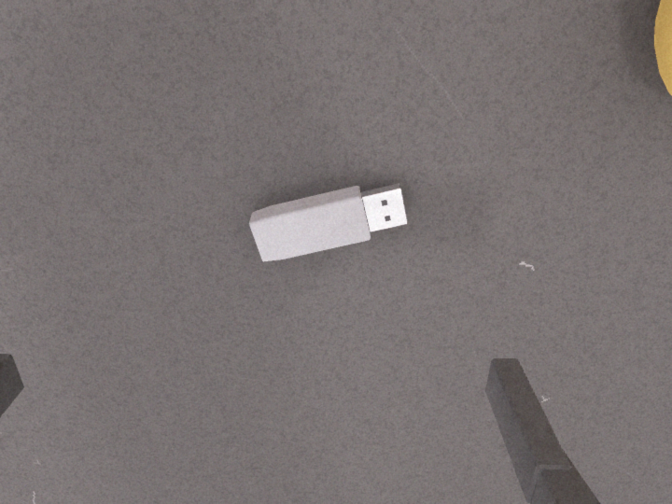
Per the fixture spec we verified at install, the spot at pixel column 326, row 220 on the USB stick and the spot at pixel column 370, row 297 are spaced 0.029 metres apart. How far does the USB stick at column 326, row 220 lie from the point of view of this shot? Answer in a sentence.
That's 0.11 metres.
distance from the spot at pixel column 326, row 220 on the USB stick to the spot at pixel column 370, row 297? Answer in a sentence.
It's 0.029 metres.
